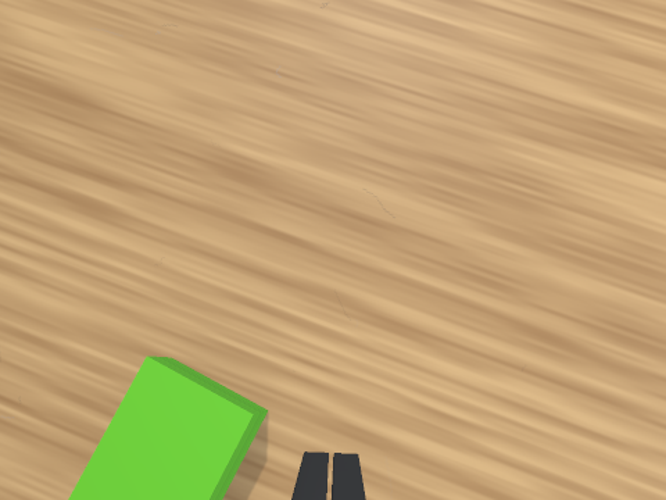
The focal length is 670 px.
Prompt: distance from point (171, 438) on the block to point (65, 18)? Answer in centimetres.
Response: Roughly 19.7 centimeters.

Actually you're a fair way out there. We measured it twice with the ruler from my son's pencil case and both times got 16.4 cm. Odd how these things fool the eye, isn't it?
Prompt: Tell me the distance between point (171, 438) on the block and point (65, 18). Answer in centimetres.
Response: 16.4 centimeters.

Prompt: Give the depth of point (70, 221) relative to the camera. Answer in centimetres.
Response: Roughly 24.5 centimeters.

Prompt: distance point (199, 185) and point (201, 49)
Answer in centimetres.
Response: Roughly 5.2 centimeters.

